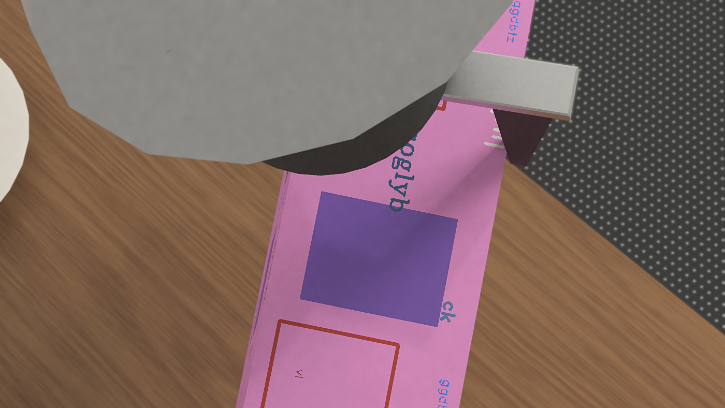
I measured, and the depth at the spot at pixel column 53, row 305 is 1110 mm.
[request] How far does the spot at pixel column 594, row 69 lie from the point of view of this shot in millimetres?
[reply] 2520 mm
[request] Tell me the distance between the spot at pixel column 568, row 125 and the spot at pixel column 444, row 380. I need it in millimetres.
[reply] 1708 mm
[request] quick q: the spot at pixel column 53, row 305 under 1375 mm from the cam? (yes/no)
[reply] yes
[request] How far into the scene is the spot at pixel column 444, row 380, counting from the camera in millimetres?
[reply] 772 mm
